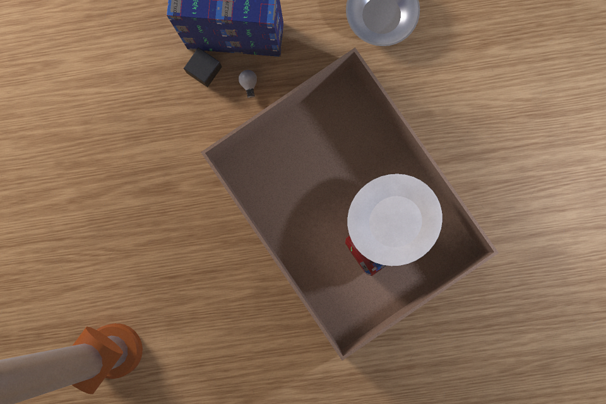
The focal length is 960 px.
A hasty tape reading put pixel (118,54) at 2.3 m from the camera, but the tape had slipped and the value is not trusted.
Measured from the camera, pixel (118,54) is 1.7 m away.
